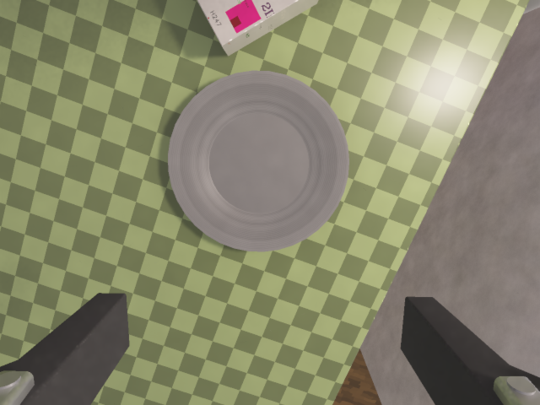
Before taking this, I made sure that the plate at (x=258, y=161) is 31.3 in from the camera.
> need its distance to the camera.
31.3 in
